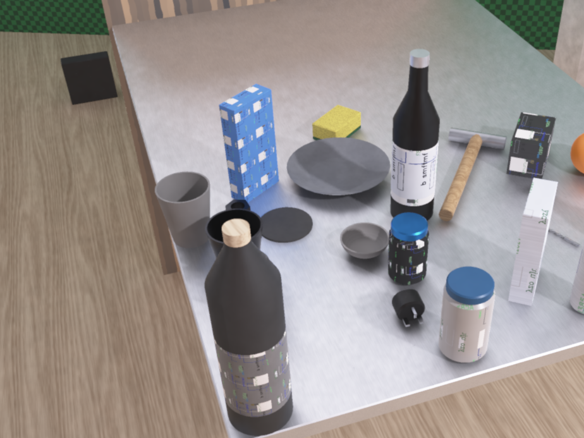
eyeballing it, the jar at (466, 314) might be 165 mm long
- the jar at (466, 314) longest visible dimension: 138 mm
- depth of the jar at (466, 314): 1017 mm
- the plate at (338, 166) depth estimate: 1463 mm
